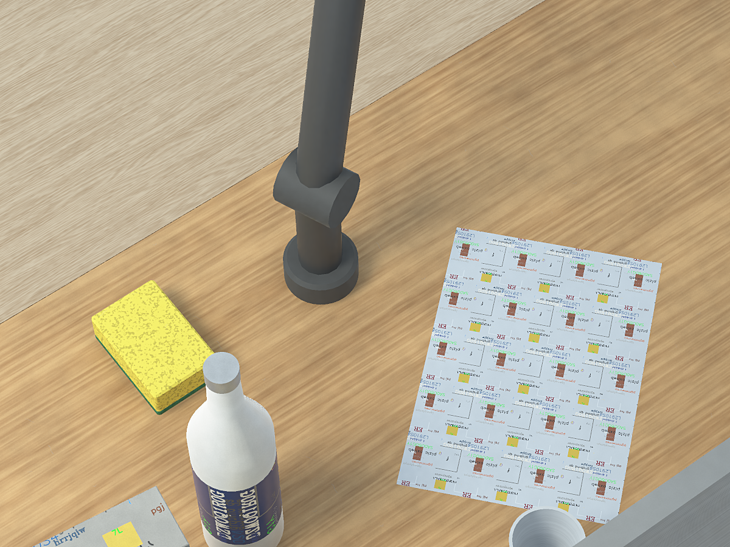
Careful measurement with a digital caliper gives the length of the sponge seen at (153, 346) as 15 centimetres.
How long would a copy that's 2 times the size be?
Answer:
30 centimetres.
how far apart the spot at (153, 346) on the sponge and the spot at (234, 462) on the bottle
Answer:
About 35 centimetres.
